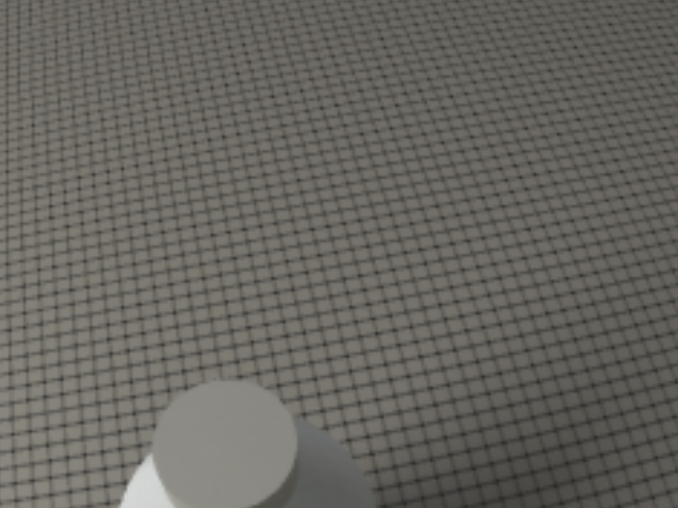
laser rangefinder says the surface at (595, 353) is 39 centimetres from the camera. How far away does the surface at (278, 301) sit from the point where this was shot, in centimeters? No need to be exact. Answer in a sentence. The camera sees the surface at (278, 301) at a depth of 41 centimetres.
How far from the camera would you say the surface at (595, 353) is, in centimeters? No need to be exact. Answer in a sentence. The surface at (595, 353) is at a depth of 39 centimetres.
